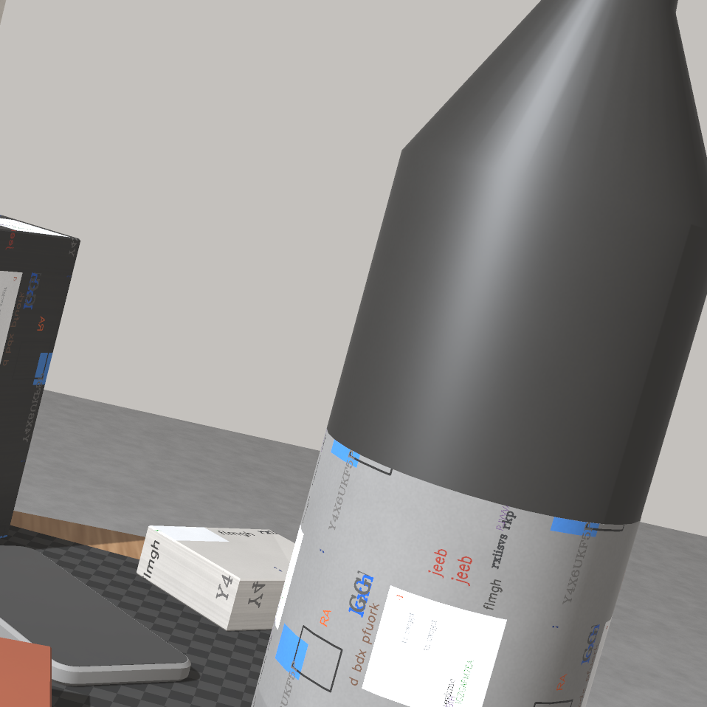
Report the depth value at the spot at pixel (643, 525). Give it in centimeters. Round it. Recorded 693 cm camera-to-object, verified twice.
693
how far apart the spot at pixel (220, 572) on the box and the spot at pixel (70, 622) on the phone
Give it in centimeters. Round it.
12
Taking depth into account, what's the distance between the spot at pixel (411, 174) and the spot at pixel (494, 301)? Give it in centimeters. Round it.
5
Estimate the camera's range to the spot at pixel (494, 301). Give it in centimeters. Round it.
44
